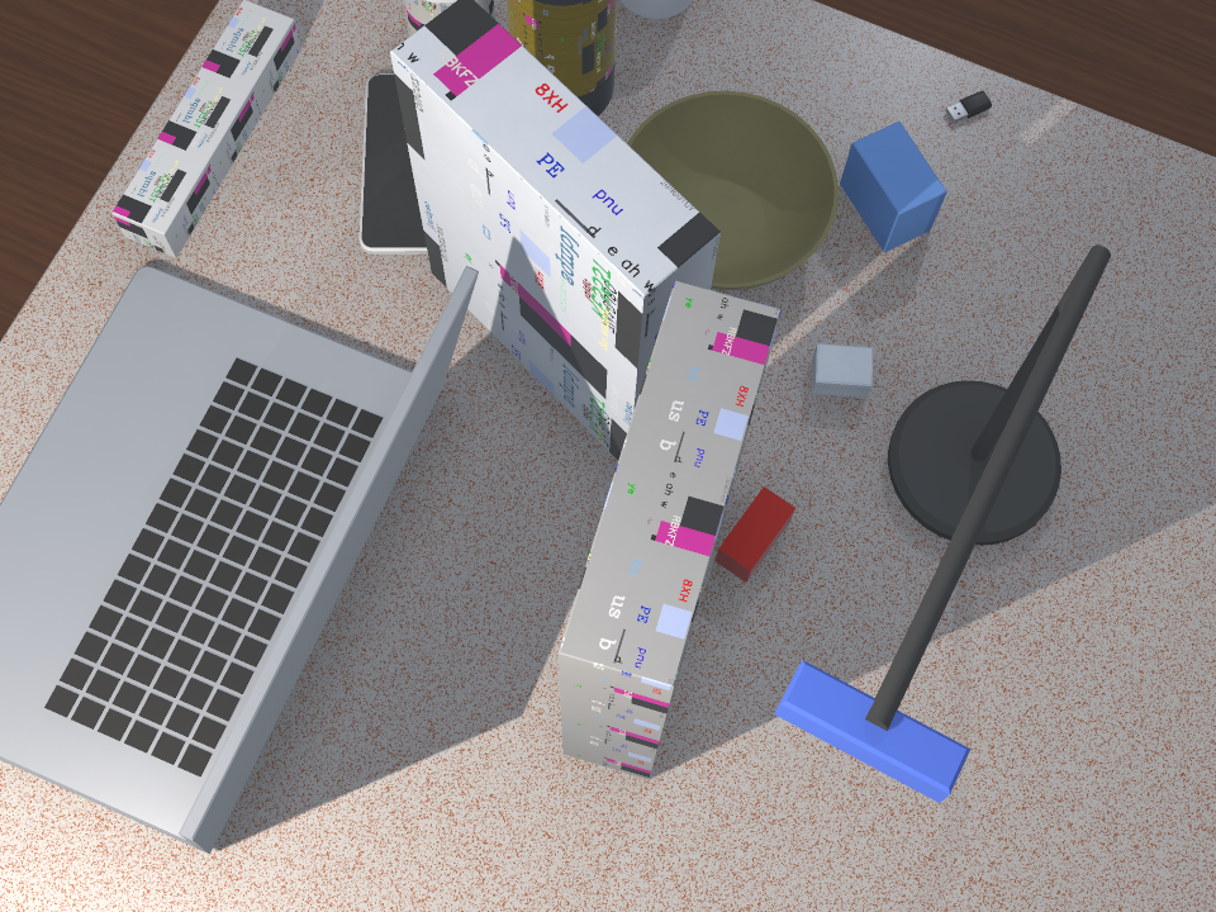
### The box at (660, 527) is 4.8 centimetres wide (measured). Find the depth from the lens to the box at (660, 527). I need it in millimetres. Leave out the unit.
680

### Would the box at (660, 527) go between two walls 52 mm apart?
yep

